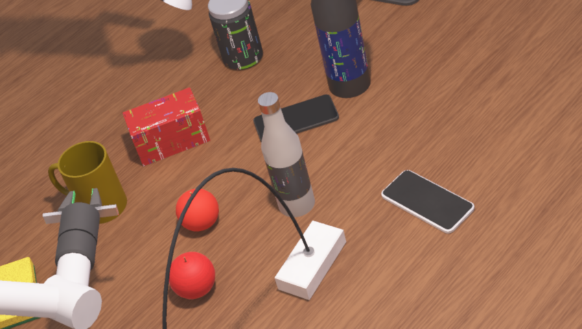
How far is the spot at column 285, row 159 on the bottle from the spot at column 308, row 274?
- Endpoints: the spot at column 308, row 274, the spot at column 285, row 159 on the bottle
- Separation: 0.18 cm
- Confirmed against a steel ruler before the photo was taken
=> 0.18 cm can't be right. It looks like about 0.18 metres.
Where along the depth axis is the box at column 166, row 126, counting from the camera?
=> 1.82 metres
